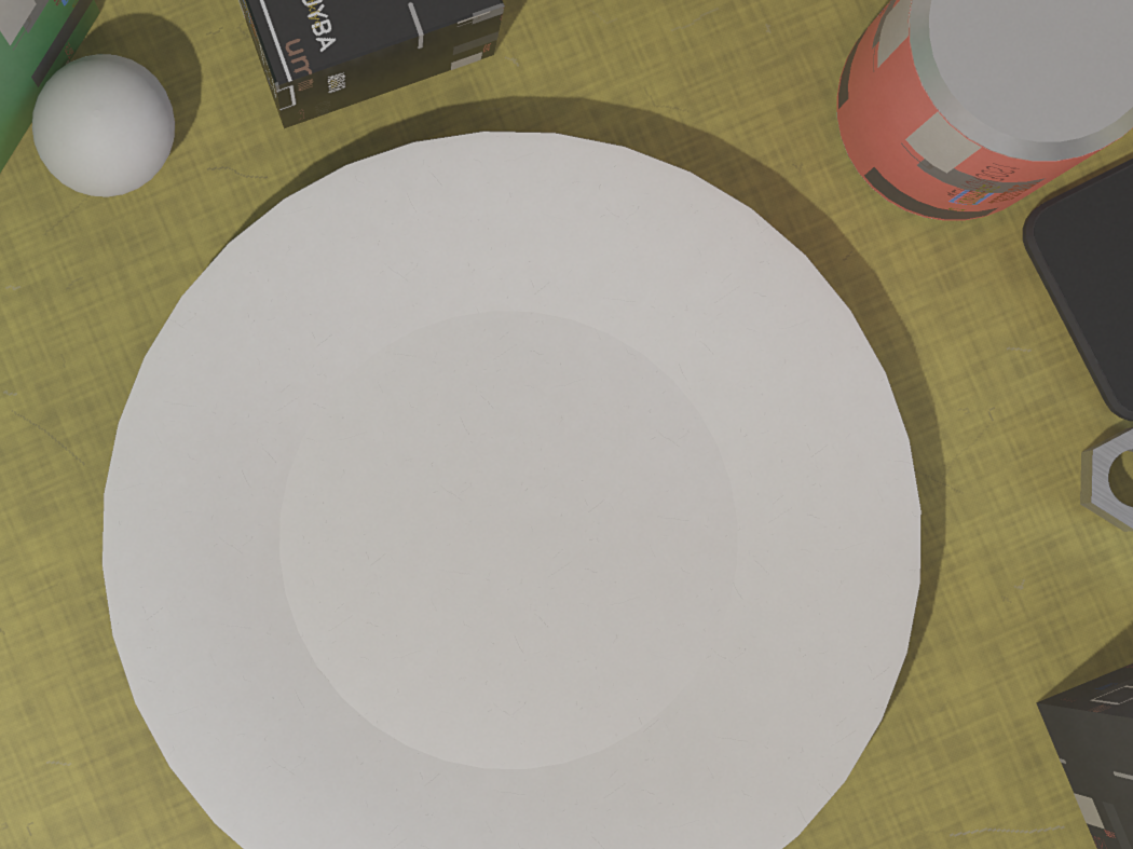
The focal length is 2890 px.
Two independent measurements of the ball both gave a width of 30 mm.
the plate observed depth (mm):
634
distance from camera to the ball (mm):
612
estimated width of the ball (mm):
30
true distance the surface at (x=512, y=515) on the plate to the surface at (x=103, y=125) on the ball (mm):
123
